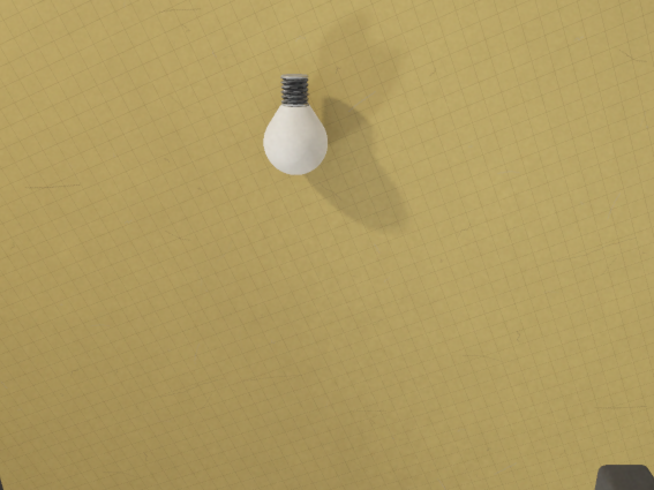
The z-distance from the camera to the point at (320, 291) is 16.5 inches.
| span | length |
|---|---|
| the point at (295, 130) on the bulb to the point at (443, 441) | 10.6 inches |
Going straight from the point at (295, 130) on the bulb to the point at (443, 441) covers 10.6 inches.
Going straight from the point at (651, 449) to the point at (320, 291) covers 11.2 inches.
